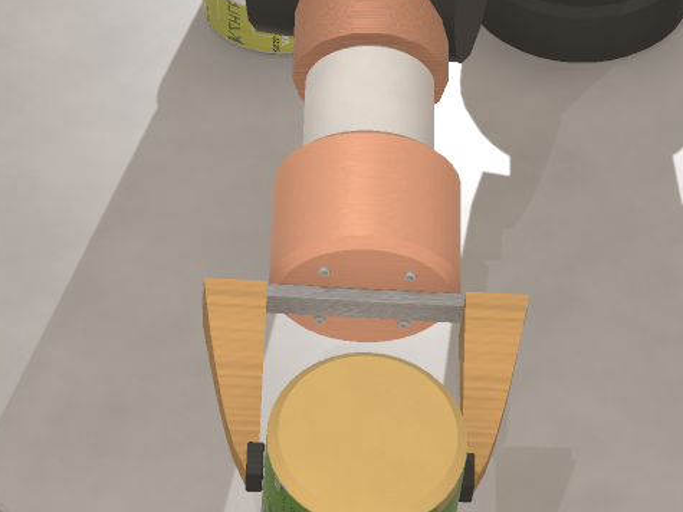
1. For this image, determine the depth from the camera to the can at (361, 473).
approx. 108.9 centimeters
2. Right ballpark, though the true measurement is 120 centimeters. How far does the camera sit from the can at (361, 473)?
120 centimeters
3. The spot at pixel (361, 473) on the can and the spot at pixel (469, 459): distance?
approx. 8.1 centimeters
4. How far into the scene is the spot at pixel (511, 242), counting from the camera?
approx. 152 centimeters
